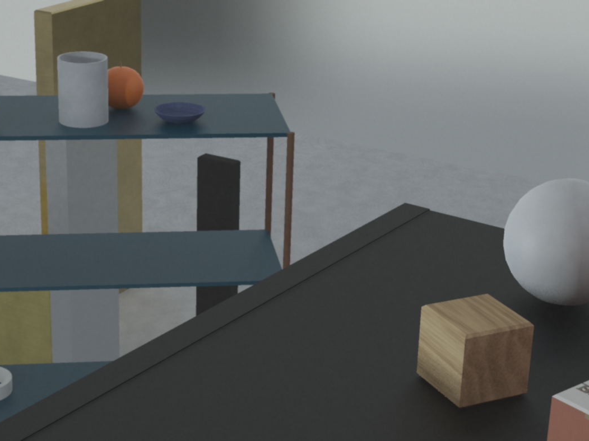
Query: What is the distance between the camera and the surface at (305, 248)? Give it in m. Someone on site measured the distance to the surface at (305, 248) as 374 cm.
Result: 3.74
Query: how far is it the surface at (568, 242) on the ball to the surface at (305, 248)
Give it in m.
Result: 3.238
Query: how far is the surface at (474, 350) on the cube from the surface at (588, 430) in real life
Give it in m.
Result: 0.099
